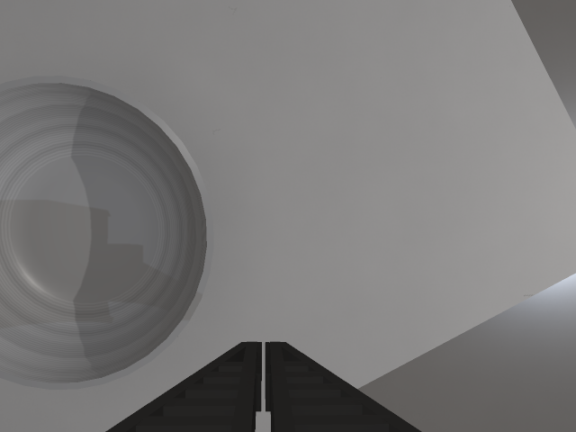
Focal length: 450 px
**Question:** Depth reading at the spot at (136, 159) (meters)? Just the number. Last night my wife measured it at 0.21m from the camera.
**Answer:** 0.21

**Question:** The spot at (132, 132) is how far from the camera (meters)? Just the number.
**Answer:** 0.201

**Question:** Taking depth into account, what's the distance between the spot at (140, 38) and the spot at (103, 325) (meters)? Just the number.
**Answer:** 0.139

